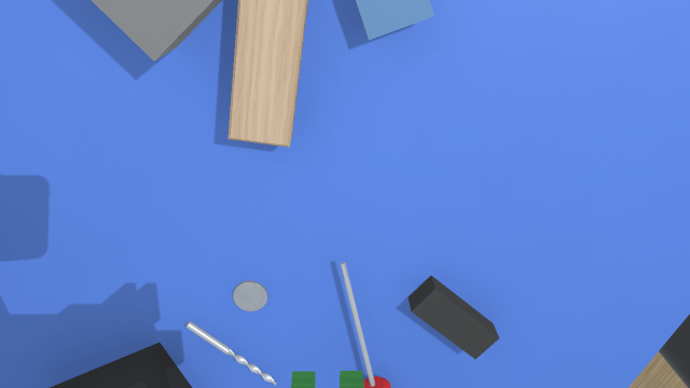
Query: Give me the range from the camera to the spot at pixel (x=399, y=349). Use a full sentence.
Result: Measured from the camera, the spot at pixel (x=399, y=349) is 345 mm away.
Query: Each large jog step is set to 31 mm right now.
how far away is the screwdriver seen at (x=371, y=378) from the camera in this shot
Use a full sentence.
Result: The camera is separated from the screwdriver seen at (x=371, y=378) by 338 mm.
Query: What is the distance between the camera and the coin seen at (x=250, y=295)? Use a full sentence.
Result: The camera is separated from the coin seen at (x=250, y=295) by 326 mm.
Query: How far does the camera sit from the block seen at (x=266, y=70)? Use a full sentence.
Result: The range from the camera to the block seen at (x=266, y=70) is 258 mm.
